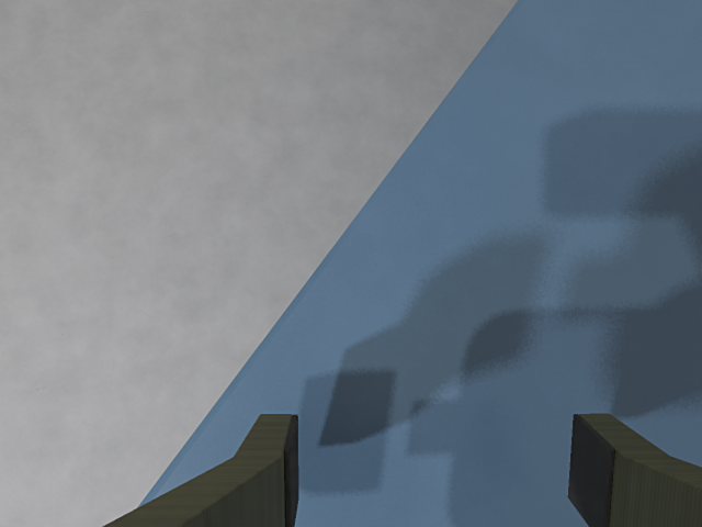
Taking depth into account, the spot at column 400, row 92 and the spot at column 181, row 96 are 41.5 cm apart.
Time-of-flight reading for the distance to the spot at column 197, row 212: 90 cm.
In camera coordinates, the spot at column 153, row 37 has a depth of 96.4 cm.
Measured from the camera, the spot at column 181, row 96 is 94.5 cm away.
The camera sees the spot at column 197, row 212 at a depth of 90 cm.
